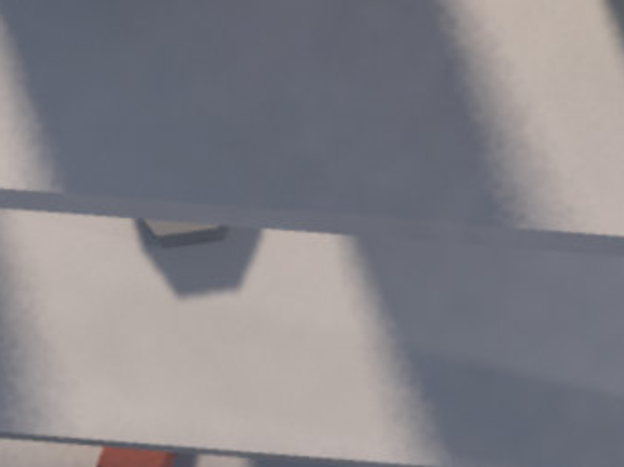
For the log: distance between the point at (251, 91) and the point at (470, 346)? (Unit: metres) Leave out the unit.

0.249

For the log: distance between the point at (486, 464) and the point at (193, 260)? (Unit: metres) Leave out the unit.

0.087

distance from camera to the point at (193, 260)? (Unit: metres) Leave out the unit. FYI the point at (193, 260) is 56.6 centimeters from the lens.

0.566

